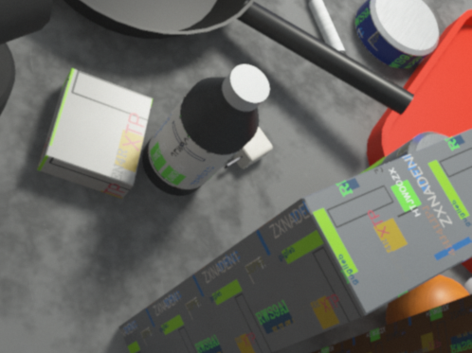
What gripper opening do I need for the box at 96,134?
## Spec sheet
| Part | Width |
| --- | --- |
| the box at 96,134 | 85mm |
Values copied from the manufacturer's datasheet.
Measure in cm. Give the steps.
True span = 8.5 cm (your figure)
There's nothing to calculate: the width is 8.5 cm.
